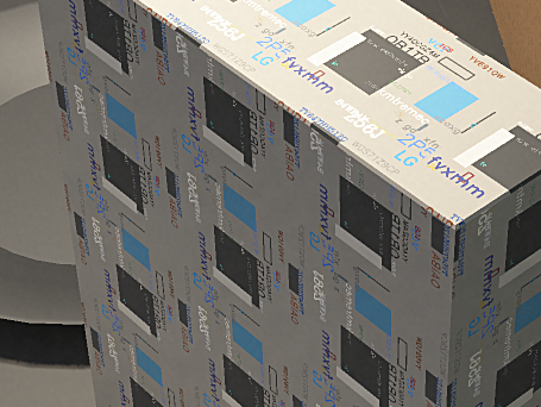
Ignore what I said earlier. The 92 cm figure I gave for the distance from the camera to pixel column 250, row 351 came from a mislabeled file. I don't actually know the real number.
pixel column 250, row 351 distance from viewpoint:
59 cm.
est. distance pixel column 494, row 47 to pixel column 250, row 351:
43 cm.
